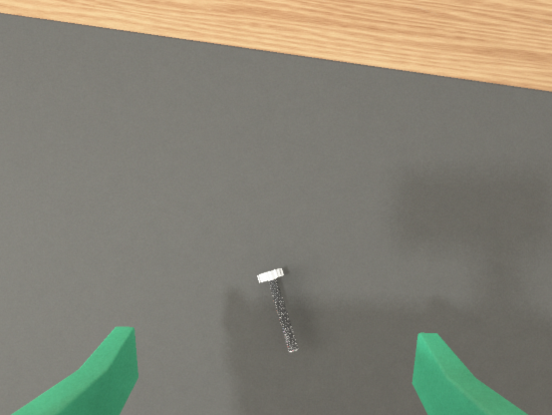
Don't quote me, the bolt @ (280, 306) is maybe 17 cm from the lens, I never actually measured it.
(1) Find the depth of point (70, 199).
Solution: Along the camera's viewing axis, point (70, 199) is 24.4 cm out.
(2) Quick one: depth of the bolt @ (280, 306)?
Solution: In camera coordinates, the bolt @ (280, 306) has a depth of 20.8 cm.
